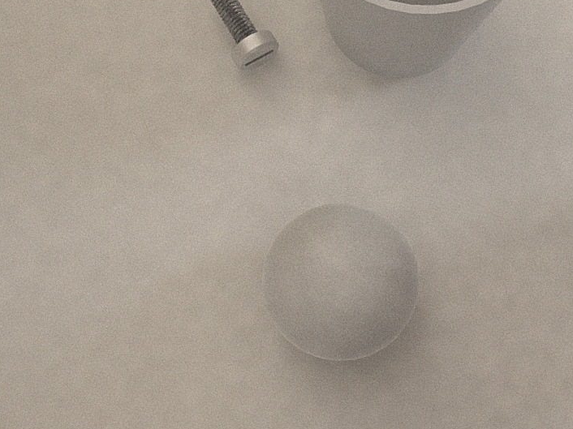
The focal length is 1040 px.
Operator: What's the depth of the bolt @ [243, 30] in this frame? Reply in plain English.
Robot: Maybe 41.7 centimeters.
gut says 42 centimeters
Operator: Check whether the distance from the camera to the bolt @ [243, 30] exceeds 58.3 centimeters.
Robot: no
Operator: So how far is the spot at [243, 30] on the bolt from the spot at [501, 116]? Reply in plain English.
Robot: Estimated: 11 centimeters.
